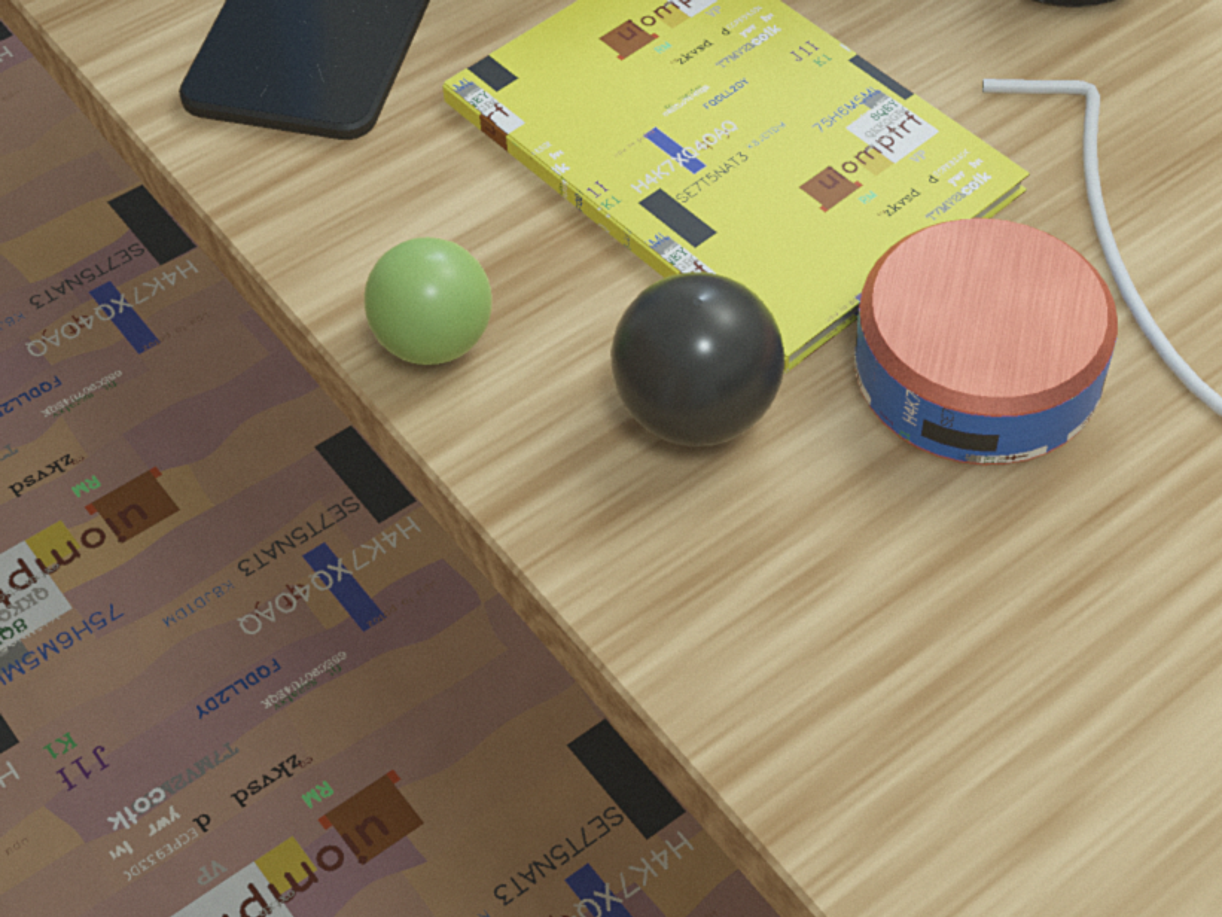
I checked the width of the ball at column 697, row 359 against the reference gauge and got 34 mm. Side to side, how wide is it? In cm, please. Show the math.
Actual size = 3.4 cm (given)
Answer: 3.4 cm
